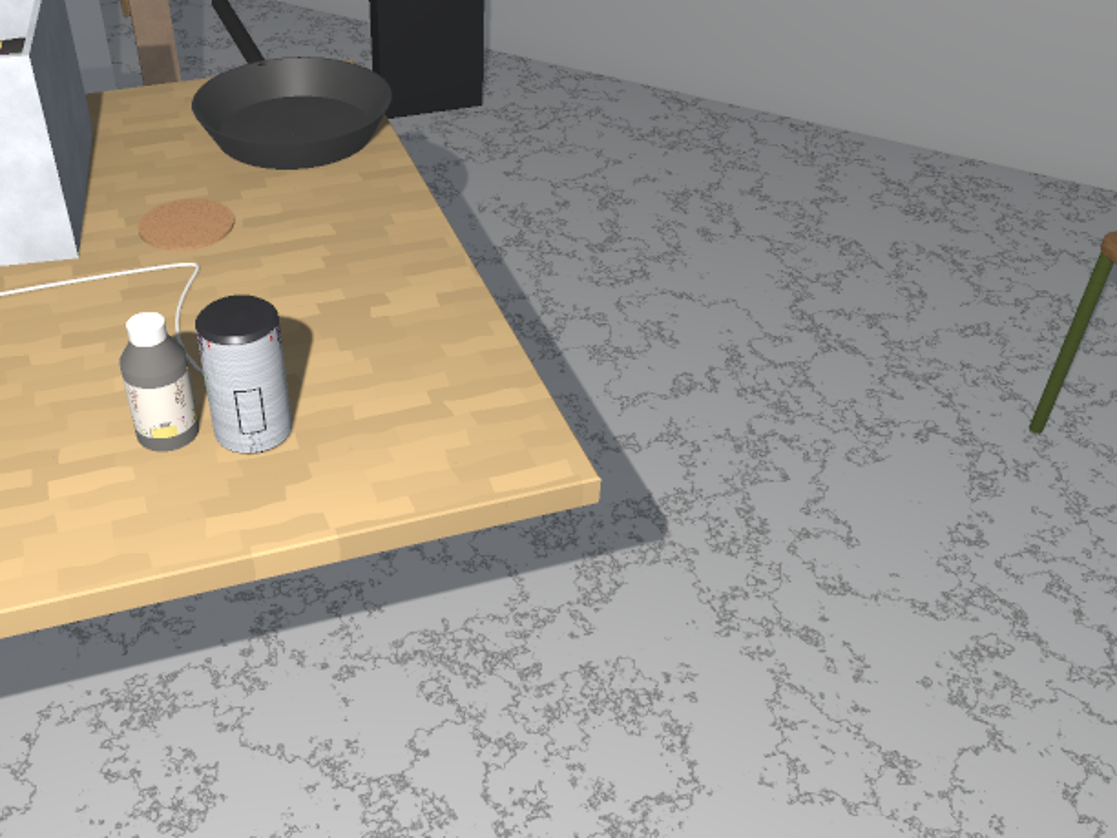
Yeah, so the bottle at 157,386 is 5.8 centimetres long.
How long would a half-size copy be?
2.9 centimetres
